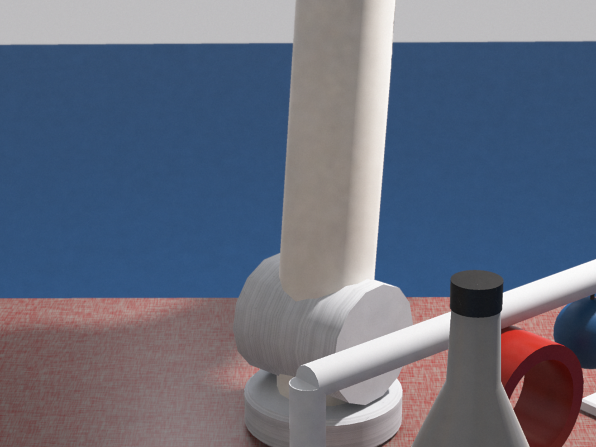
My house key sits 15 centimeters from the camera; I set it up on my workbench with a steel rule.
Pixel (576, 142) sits 437.8 centimeters from the camera.
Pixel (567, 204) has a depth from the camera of 389.8 centimeters.
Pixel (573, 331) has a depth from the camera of 123.9 centimeters.
